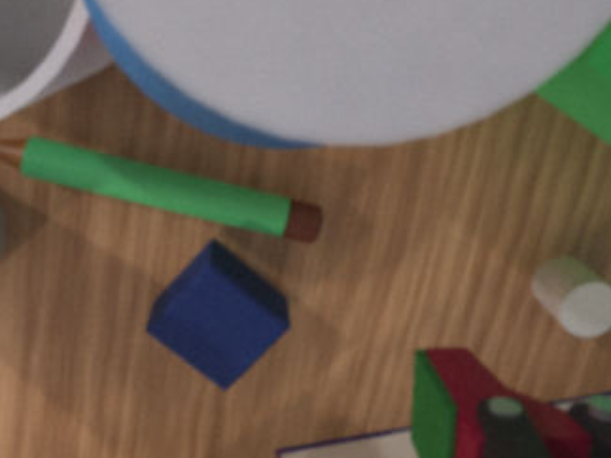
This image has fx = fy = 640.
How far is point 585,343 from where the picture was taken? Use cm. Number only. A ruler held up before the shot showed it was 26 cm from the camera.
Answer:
26
